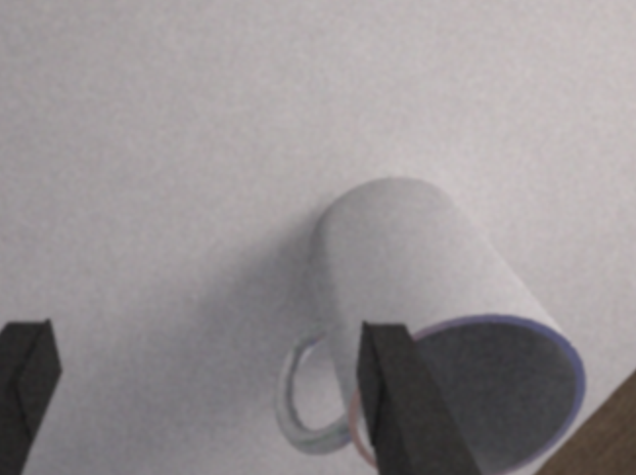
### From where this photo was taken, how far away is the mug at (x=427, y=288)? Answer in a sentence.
The camera sees the mug at (x=427, y=288) at a depth of 20 cm.

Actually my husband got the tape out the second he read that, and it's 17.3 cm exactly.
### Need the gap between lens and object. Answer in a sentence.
Relative to the camera, the mug at (x=427, y=288) sits at a depth of 17.3 cm.

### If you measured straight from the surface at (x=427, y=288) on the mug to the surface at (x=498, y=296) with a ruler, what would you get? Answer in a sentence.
The Euclidean distance from the surface at (x=427, y=288) on the mug to the surface at (x=498, y=296) measures 1.9 cm.

